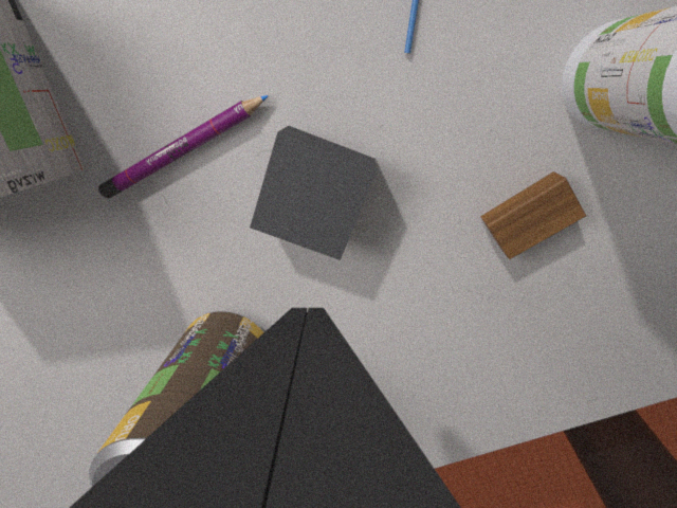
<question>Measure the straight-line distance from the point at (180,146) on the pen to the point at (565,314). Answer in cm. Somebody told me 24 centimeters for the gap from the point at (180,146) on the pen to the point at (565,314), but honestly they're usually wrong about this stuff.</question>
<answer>As the crow flies, the point at (180,146) on the pen to the point at (565,314) is 27.3 cm.</answer>
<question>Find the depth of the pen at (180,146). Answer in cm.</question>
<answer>Along the camera's viewing axis, the pen at (180,146) is 24.3 cm out.</answer>
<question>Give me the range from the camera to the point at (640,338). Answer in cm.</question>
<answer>The camera sees the point at (640,338) at a depth of 28.5 cm.</answer>
